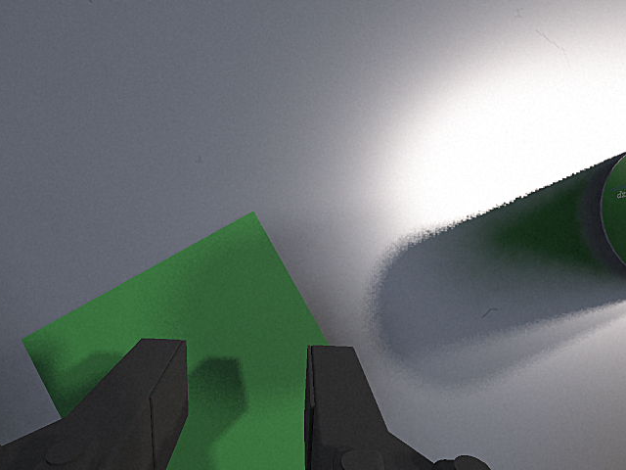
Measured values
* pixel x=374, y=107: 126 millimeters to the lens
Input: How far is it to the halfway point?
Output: 63 millimeters.
